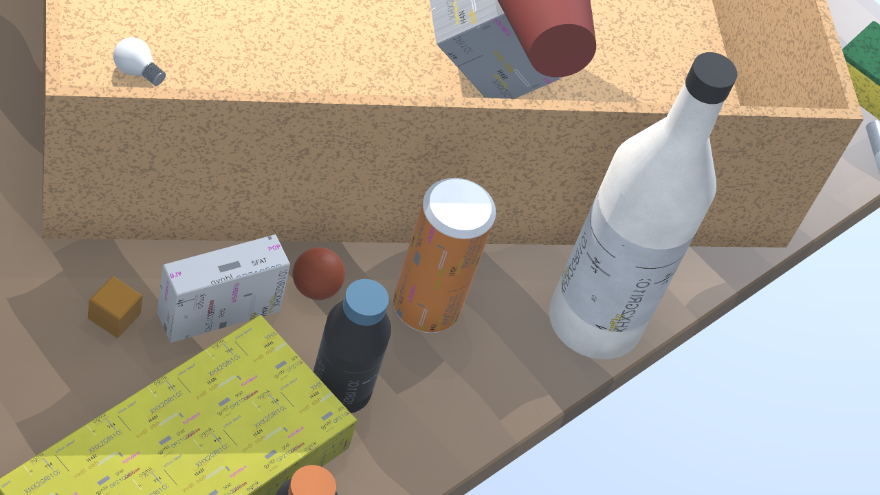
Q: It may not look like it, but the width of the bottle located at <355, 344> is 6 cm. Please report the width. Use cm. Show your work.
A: Actual size = 6.0 cm, as given
No estimate is needed, so the answer is 6.0 cm.
